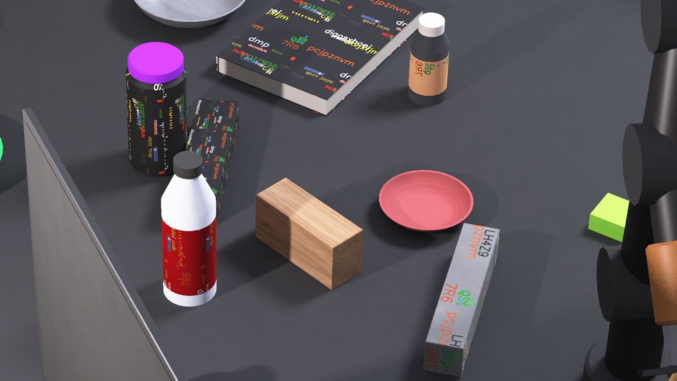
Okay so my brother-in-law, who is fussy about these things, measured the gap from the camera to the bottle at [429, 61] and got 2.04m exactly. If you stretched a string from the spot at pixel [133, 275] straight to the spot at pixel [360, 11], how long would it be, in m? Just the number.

0.4

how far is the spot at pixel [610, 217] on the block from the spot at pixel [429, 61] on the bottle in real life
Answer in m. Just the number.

0.23

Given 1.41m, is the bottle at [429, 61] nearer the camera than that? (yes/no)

No

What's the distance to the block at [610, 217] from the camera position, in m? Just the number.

1.93

